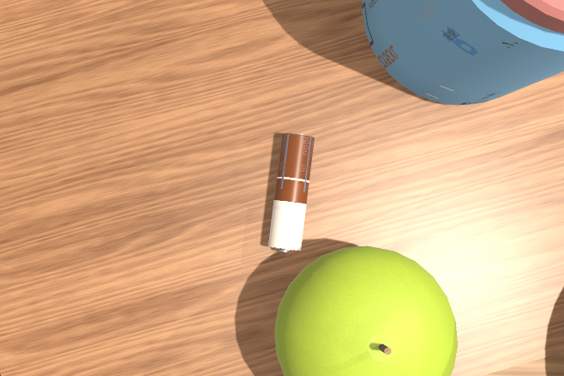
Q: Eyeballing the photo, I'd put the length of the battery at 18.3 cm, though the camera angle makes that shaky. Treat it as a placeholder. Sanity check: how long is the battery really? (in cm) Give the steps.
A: Depth ~ 39.5 cm
Edges: (283, 252), (298, 133)
Size in pixels = sqrt((298 - 283)**2 + (252 - 133)**2) = 120 px
Focal length ~ 920 px
Physical size = depth * size in pixels / focal length = 39.5 * 120 / 920 = 5.2 cm
